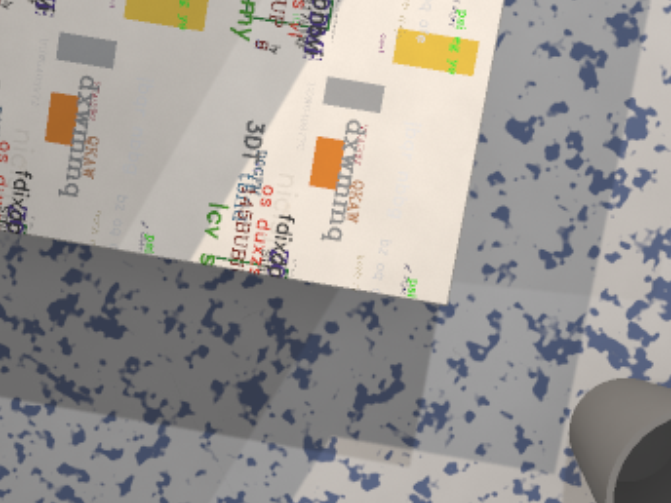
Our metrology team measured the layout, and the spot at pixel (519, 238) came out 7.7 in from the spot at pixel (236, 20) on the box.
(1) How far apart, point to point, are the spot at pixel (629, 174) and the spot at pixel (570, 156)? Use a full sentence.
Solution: The Euclidean distance from the spot at pixel (629, 174) to the spot at pixel (570, 156) measures 1.3 in.
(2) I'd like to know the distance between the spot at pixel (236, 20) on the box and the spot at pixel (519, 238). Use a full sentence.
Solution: Measured point to point, the spot at pixel (236, 20) on the box and the spot at pixel (519, 238) are 7.7 in apart.
